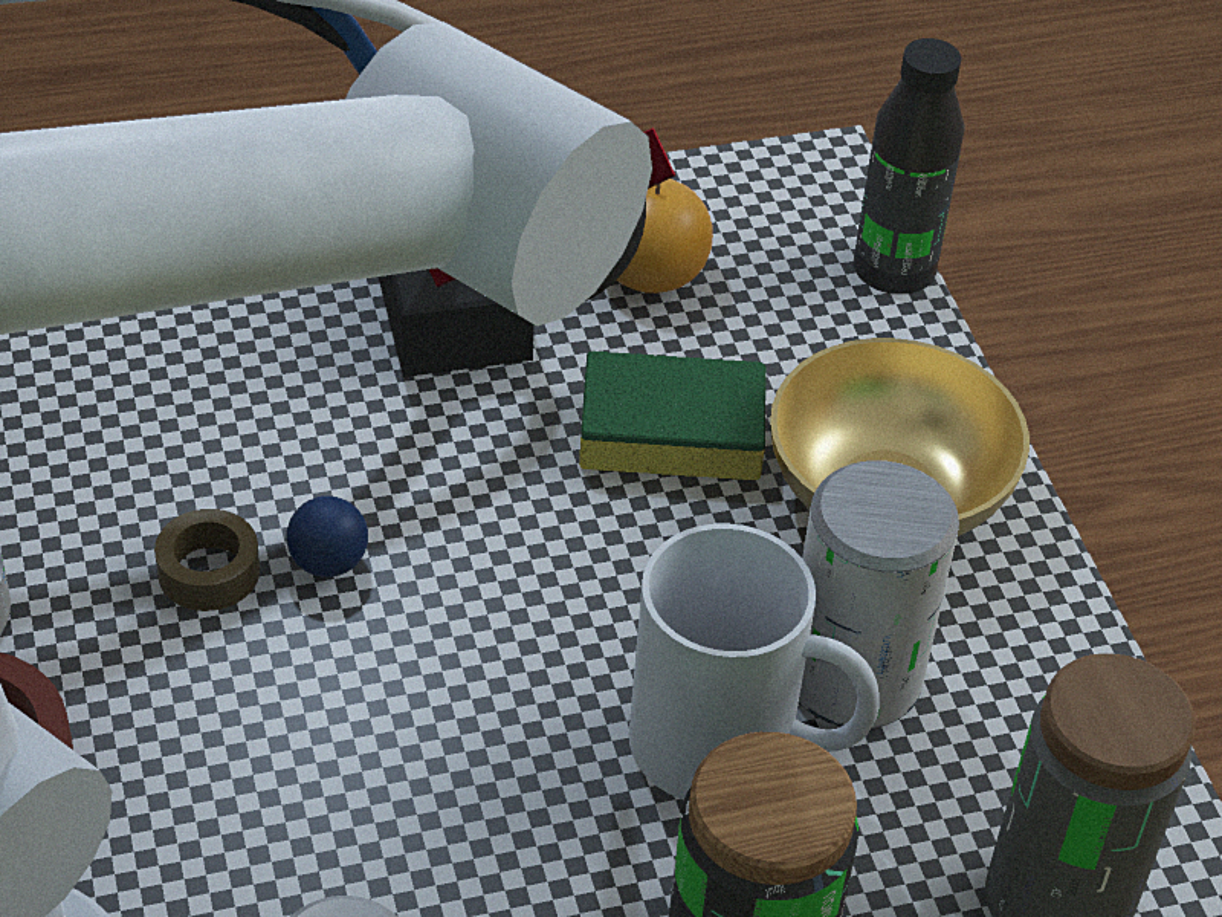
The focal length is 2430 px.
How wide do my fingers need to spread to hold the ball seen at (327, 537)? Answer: About 3.9 cm.
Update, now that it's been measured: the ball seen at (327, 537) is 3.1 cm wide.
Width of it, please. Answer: 3.1 cm.
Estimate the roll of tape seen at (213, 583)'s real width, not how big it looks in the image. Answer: About 3.9 cm.
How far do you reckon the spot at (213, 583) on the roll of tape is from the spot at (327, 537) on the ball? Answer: About 4.7 cm.
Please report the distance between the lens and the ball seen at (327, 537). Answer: About 93.2 cm.
